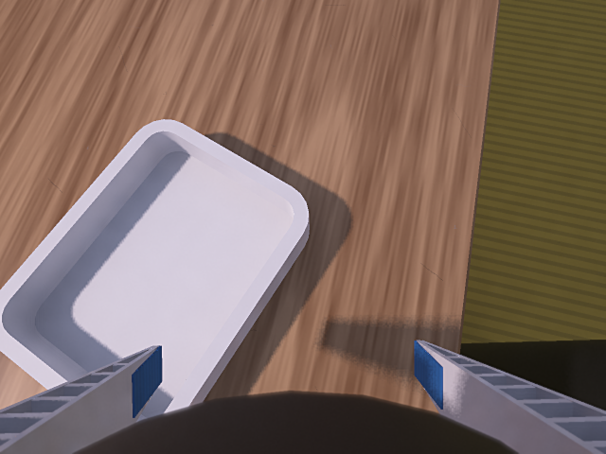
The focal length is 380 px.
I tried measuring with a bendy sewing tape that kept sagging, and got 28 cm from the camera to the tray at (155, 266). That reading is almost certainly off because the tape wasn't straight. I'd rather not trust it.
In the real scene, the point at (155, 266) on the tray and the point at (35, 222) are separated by 8 cm, point to point.
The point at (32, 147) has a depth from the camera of 24 cm.
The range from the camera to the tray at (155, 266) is 21 cm.
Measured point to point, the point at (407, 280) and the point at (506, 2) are 116 cm apart.
